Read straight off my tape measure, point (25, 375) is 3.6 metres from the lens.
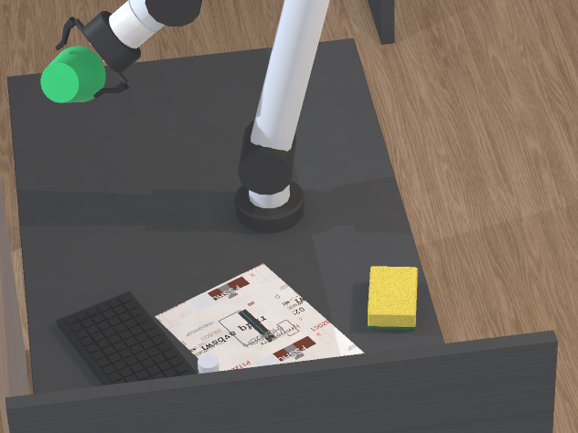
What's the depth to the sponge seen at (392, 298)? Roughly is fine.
2.9 metres.

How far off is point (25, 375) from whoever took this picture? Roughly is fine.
3.6 metres.

